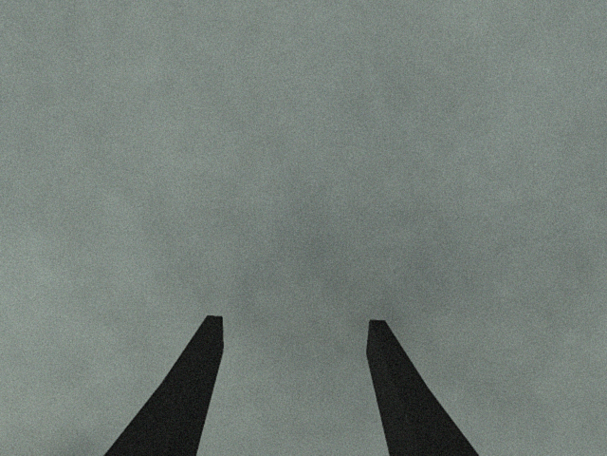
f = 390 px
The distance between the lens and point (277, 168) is 11 centimetres.
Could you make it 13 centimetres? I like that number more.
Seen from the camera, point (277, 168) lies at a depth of 11 centimetres.
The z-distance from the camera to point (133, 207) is 12 centimetres.
